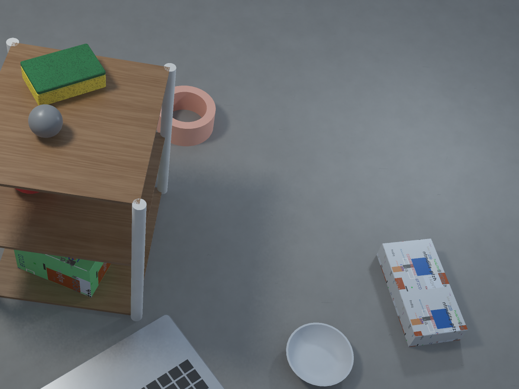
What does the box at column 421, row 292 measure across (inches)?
About 3.8 in across.
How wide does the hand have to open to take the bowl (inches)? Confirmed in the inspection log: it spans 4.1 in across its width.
That's given as 4.1 in.
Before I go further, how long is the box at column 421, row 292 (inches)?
7.1 in.
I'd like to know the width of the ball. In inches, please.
1.6 in wide.
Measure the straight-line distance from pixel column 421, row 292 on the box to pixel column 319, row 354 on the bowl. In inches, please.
Straight line: 7.8 in.
